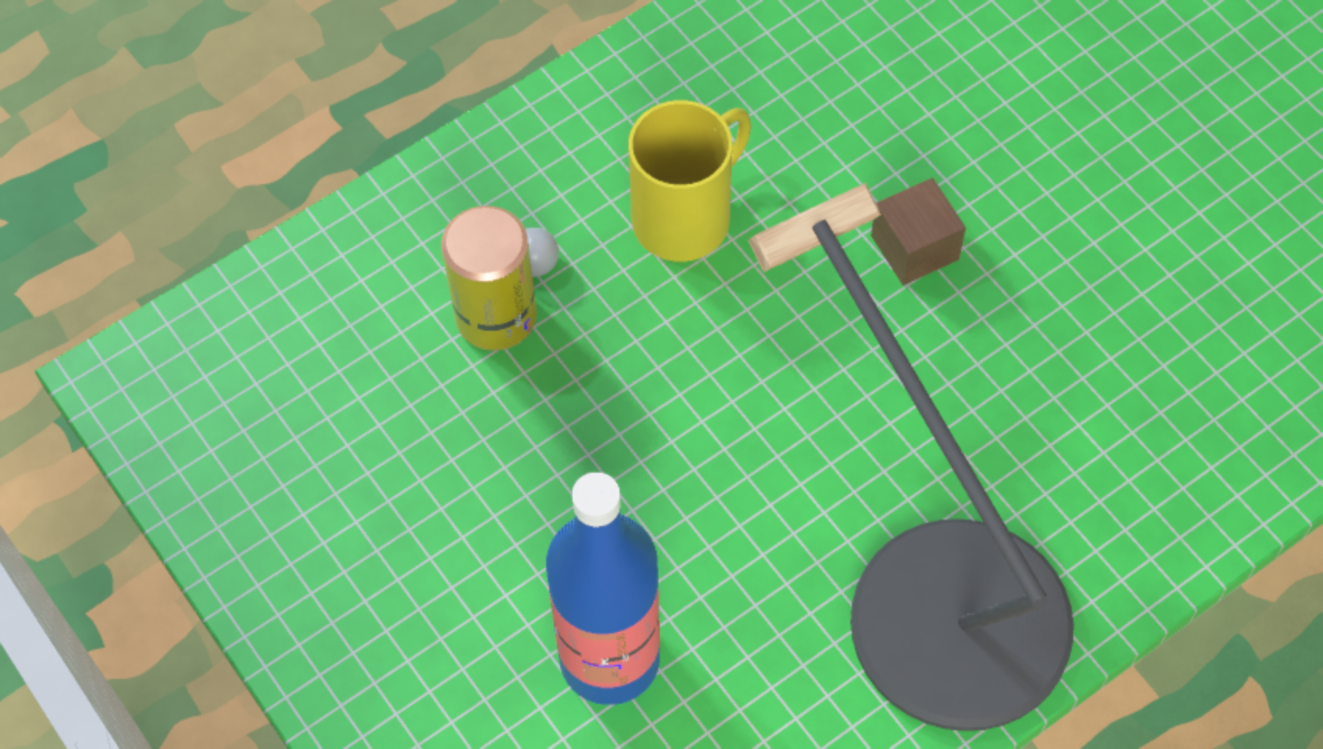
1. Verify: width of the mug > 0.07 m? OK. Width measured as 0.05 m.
no
